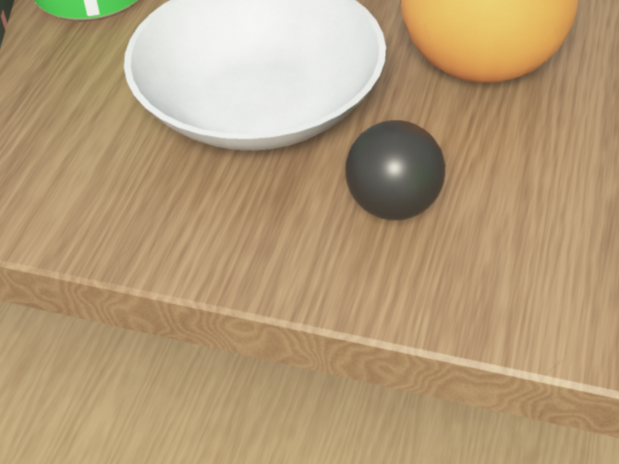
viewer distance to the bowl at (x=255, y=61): 51.6 centimeters
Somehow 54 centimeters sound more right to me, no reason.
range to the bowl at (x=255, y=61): 51.6 centimeters
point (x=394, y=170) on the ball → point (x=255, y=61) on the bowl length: 13.5 centimeters
